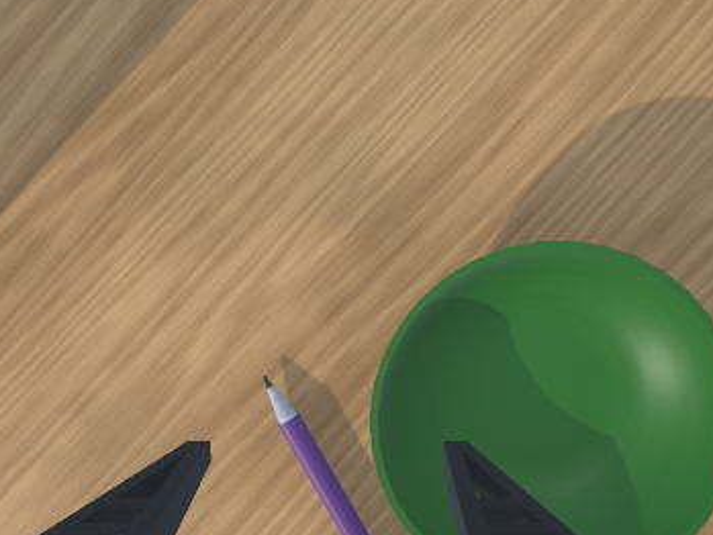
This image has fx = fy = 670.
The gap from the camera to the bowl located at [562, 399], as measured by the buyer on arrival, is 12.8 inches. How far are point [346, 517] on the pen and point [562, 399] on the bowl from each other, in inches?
4.8

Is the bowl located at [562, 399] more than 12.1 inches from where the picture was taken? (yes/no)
Yes

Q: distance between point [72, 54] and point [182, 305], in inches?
5.2

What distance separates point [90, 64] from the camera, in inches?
12.6

